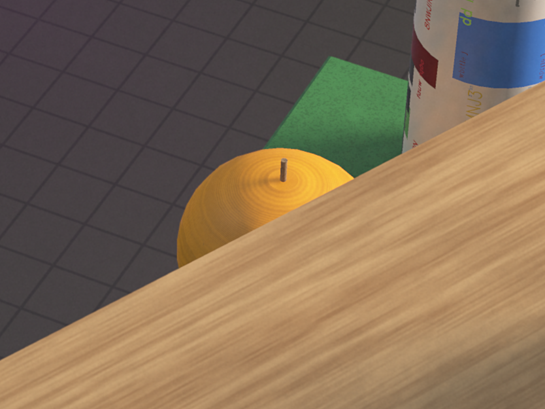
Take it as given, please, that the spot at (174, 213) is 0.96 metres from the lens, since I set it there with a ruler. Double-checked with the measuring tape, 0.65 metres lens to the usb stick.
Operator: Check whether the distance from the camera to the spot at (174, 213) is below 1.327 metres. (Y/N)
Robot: Y
